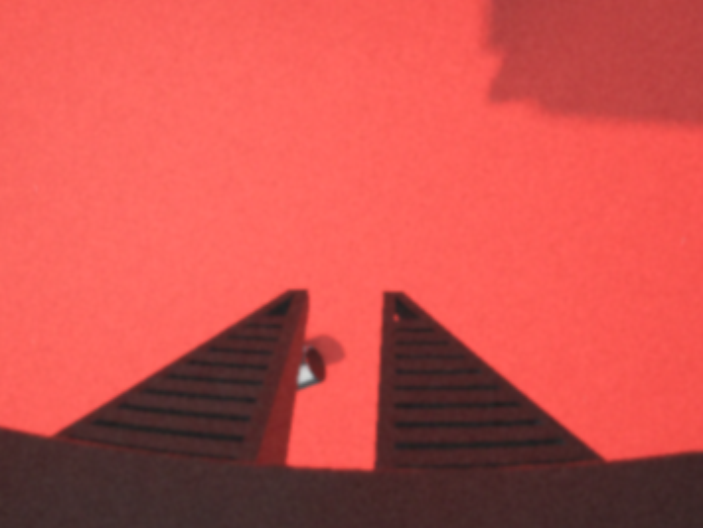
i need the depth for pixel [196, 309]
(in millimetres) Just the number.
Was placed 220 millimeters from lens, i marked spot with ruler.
220
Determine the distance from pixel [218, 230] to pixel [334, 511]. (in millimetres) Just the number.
162
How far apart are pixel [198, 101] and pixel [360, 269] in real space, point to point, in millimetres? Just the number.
76
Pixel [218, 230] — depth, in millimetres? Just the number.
202
